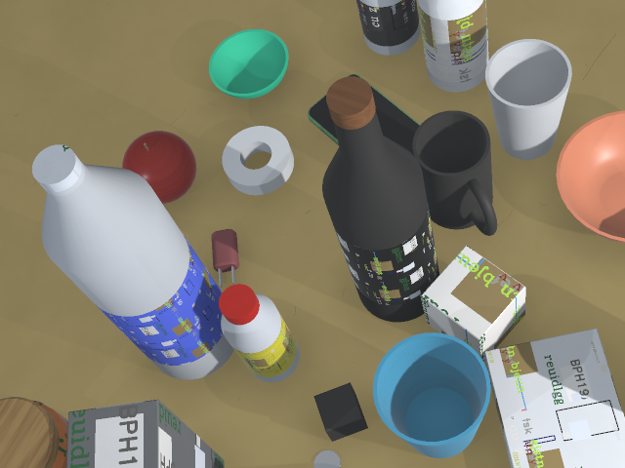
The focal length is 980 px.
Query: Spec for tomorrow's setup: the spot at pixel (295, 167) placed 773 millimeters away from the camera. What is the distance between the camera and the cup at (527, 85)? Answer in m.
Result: 0.907
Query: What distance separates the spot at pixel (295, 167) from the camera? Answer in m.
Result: 0.969
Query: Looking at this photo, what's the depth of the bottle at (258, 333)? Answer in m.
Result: 0.785
